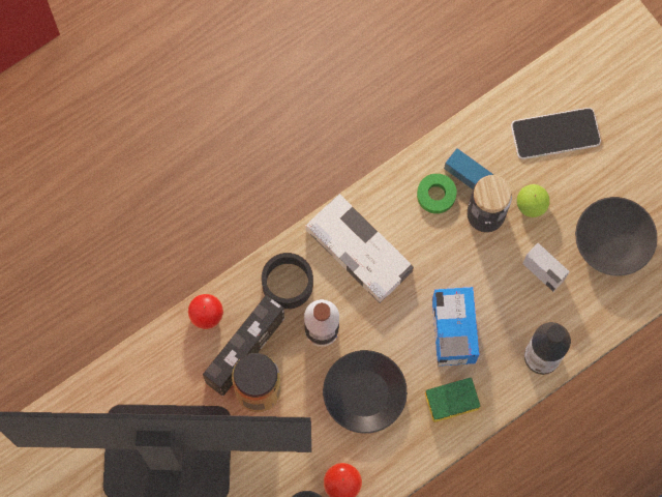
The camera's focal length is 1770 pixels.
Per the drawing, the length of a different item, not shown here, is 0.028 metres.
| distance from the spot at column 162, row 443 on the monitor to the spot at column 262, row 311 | 0.4 metres |
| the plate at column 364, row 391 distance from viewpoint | 3.1 metres |
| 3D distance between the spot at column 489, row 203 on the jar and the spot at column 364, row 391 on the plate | 0.4 metres |
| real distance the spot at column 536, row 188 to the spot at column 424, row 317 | 0.3 metres |
